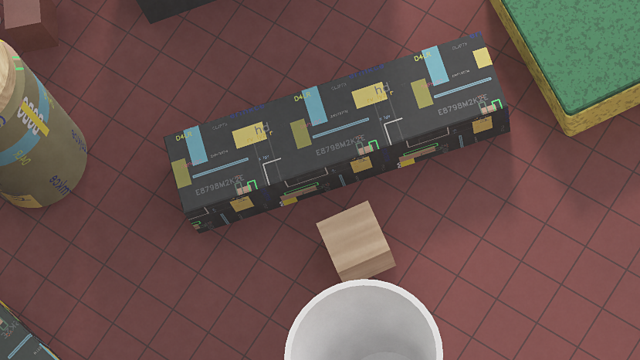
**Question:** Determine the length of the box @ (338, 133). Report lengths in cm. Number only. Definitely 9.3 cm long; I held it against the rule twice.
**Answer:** 9.3

